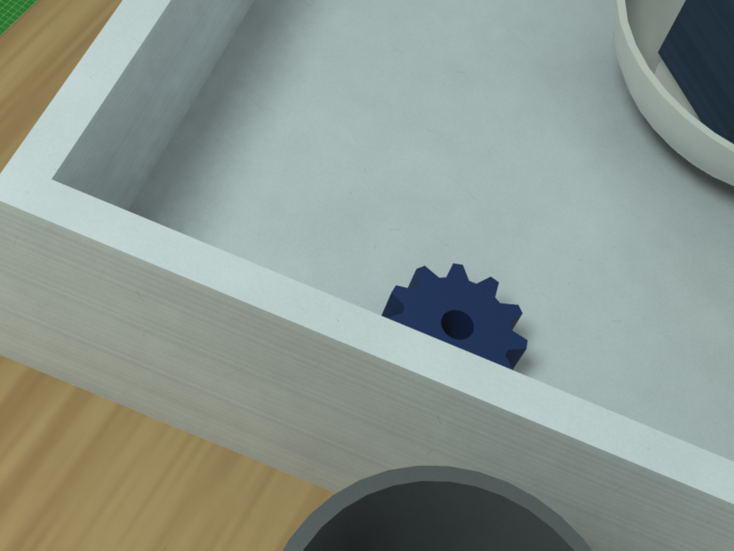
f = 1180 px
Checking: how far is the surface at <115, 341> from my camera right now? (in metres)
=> 0.299 metres
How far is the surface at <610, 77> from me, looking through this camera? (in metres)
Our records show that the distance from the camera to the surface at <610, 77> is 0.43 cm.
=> I think there's been a mix-up: it looks like 0.433 metres, not 0.43 cm.
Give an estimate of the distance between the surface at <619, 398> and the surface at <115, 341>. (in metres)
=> 0.154 metres
